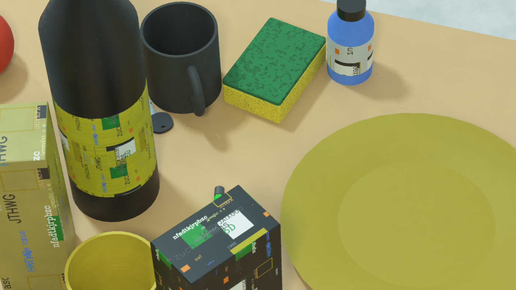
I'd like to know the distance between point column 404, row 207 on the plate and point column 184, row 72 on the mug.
0.26m.
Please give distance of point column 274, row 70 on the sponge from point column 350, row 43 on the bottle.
0.08m.
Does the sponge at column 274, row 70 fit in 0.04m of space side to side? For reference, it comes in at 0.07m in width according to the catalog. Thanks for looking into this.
No.
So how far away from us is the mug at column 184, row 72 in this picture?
1.38m.
